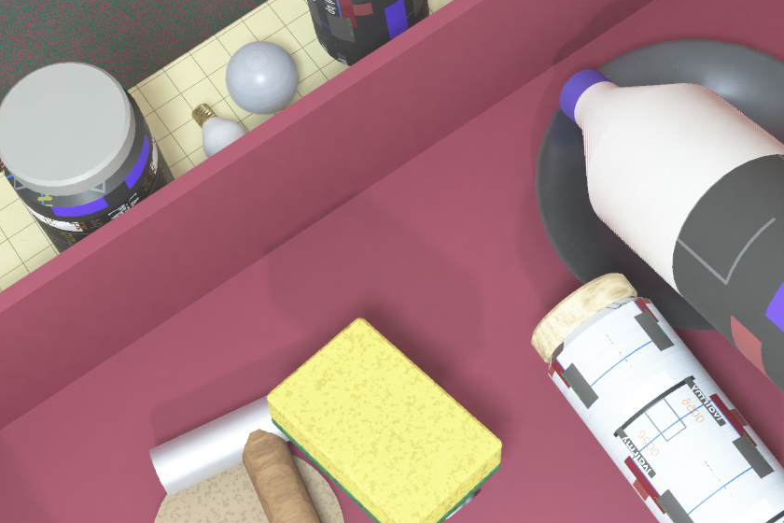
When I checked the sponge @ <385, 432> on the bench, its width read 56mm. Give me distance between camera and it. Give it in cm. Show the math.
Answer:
True size ≈ 5.6 cm (as stated)
Edges: (335, 482), (432, 380)
Size in the image = √((432 - 335)² + (482 - 380)²) = 141 px
Focal length ≈ 1670 px
Distance = focal length × true size / size in the image = 1670 × 5.6 / 141 = 66.3 cm
